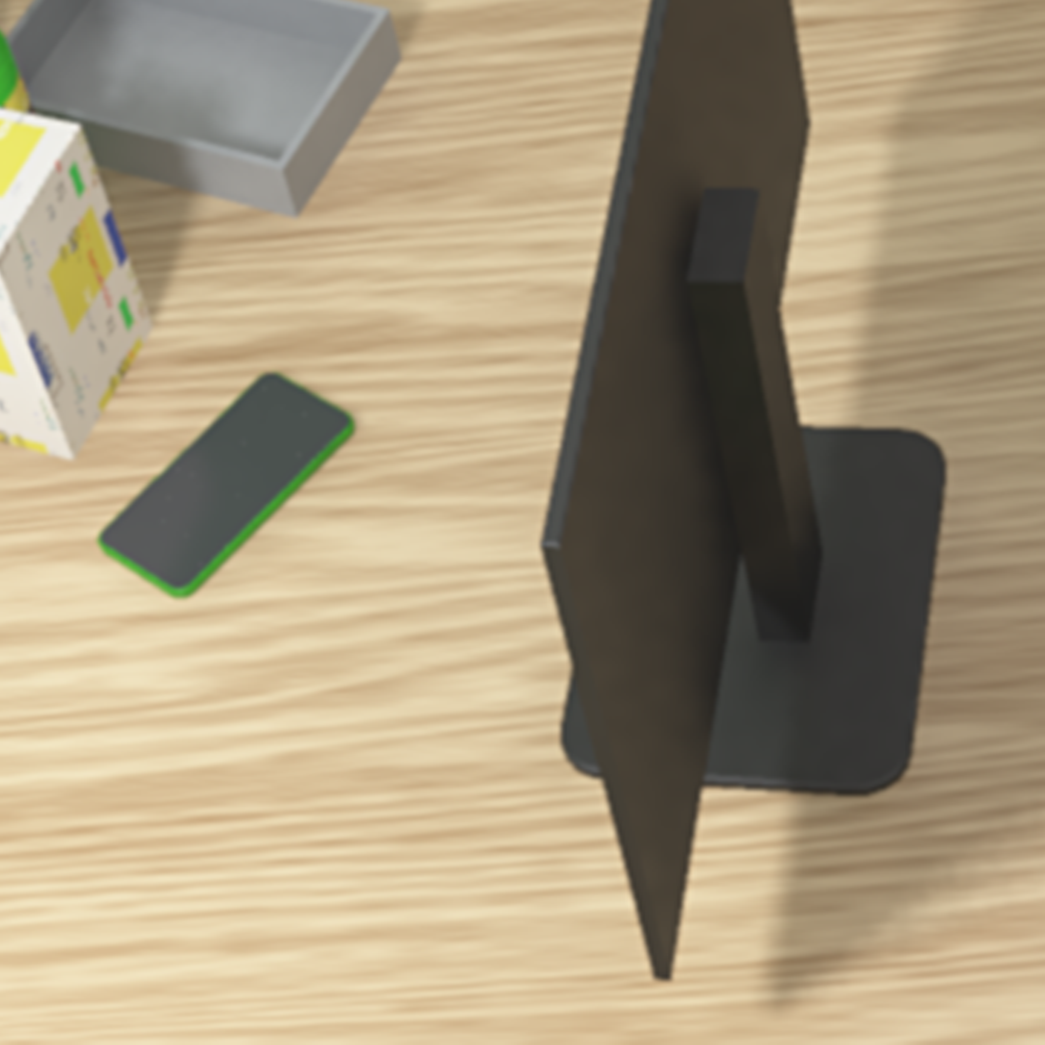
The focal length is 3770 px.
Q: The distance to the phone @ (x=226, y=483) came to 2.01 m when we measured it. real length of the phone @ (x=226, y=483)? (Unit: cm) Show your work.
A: Depth = 201.0 cm (from the question)
Opposite edges: (137, 572), (317, 393)
Size in the image = sqrt((317 - 137)**2 + (572 - 393)**2) = 254 px
Real size = depth * size in the image / focal length = 201.0 * 254 / 3770 = 13.5 cm
